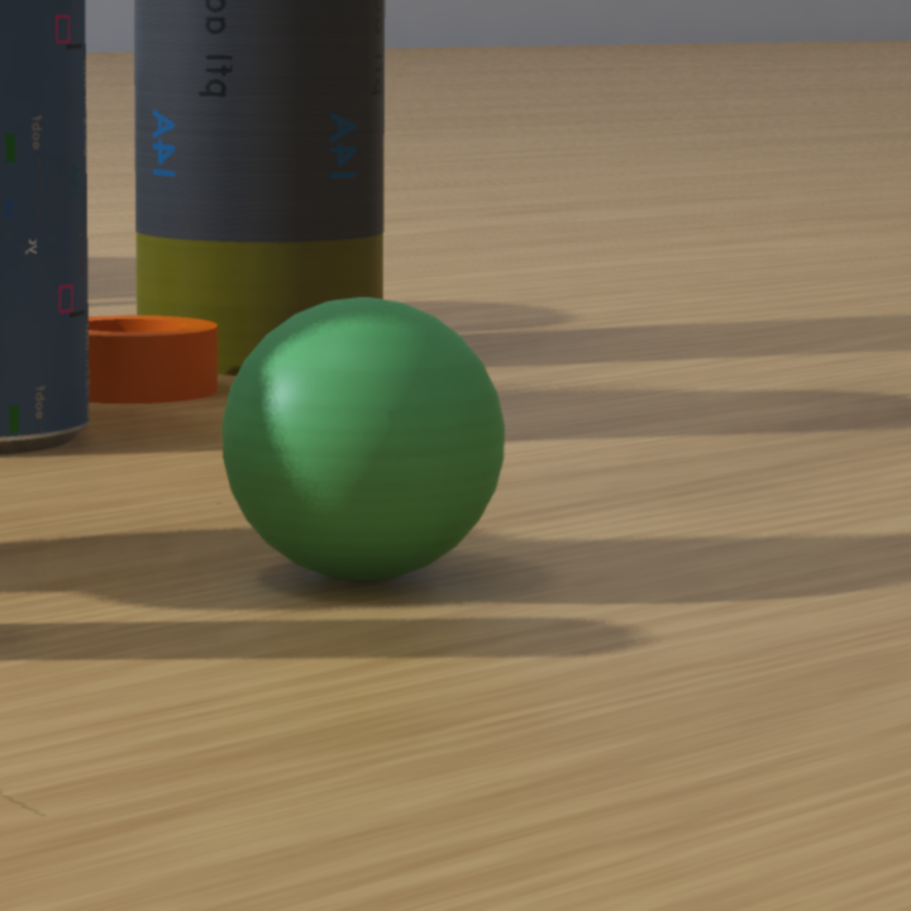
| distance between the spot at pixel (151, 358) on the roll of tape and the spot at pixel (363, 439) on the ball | 28 centimeters |
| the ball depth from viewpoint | 59 centimeters |
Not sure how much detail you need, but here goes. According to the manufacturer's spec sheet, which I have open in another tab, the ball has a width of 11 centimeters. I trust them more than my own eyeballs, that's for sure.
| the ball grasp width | 11 centimeters |
